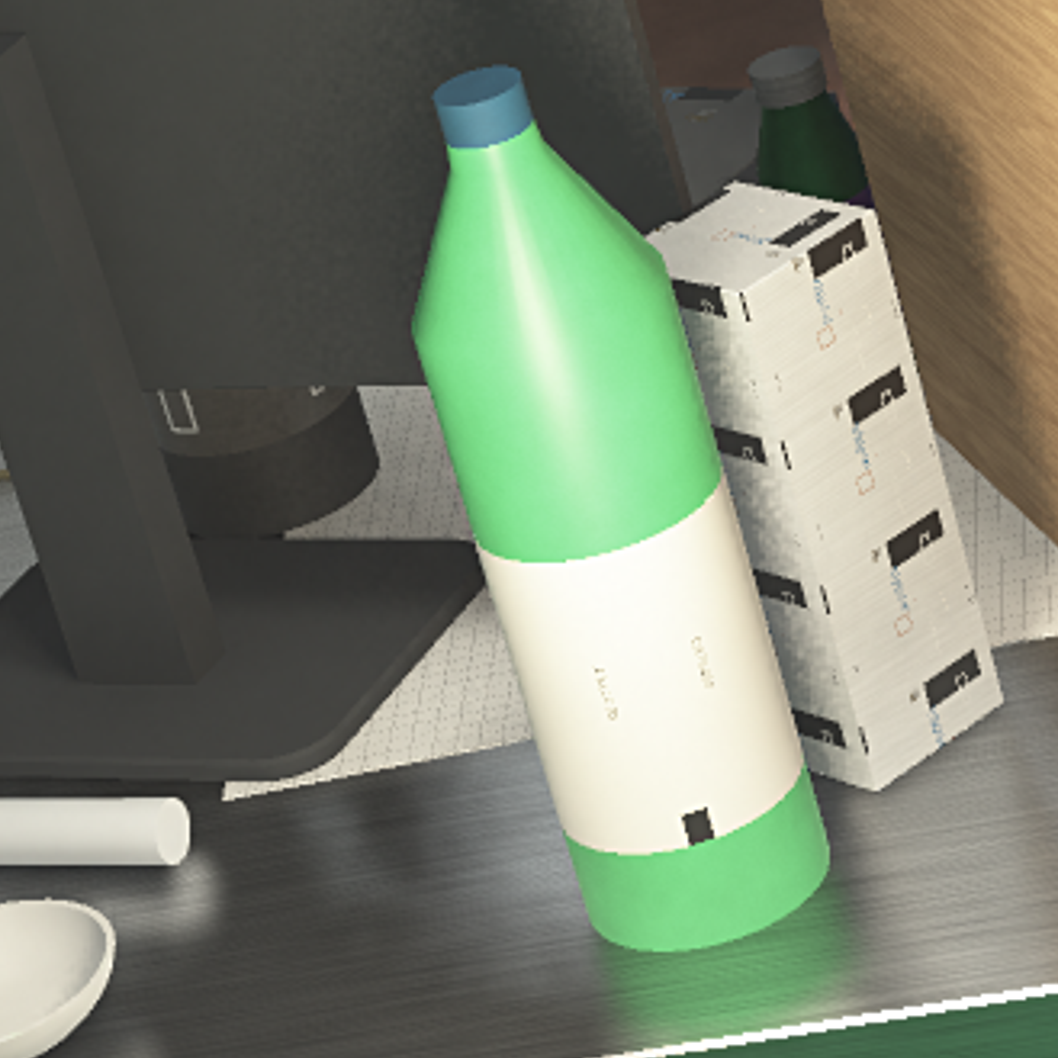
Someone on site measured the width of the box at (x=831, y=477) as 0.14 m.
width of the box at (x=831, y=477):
0.14 m
